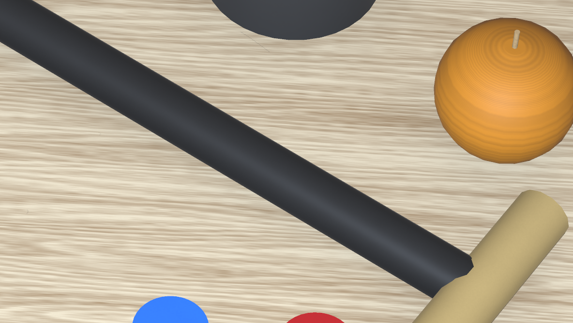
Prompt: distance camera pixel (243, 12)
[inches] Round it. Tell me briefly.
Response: The depth at pixel (243, 12) is 50 inches.

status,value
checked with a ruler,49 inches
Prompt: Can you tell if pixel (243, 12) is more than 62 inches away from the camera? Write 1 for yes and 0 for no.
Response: 0

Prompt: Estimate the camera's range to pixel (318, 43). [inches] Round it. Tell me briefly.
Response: The distance from the camera to pixel (318, 43) is 49 inches.

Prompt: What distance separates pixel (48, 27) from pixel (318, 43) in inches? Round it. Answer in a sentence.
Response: The vector from pixel (48, 27) to pixel (318, 43) has a length of 5 inches.

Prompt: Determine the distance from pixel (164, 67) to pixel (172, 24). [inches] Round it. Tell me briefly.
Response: Pixel (164, 67) and pixel (172, 24) are 1 inch apart.

